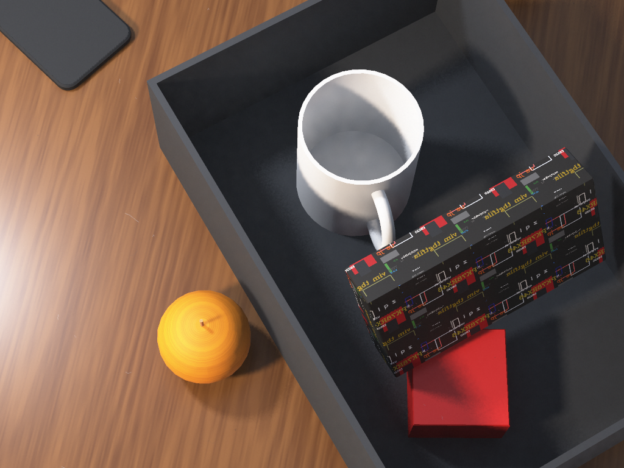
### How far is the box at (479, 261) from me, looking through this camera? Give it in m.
0.978m or so.

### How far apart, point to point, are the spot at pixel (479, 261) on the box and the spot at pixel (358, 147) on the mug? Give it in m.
Estimated: 0.198m.

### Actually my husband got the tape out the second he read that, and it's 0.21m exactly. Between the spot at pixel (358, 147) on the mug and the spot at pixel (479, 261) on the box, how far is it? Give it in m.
It's 0.21m, as stated.

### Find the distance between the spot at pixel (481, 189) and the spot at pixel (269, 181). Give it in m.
Straight line: 0.177m.

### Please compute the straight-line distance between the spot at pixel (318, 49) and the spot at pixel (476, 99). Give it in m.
0.145m

